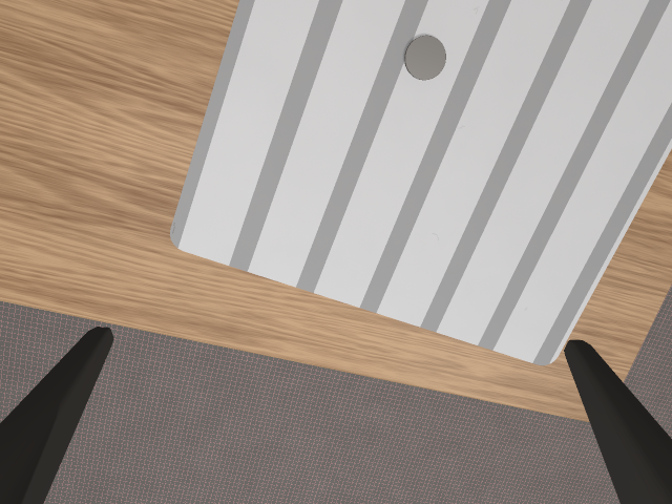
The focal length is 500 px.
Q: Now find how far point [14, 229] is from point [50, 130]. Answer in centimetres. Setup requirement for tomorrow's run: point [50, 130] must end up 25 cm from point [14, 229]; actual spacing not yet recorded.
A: They're about 6.1 cm apart.
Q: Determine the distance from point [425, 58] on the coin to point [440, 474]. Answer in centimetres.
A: I'd say 117 cm.
